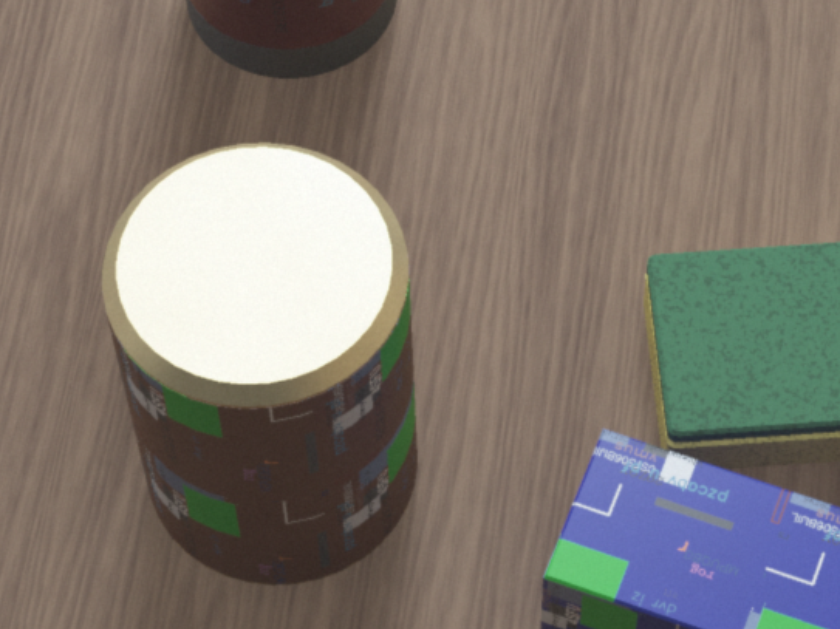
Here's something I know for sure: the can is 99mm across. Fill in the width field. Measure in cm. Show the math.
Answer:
True size = 9.9 cm (given)
So the width is 9.9 cm.
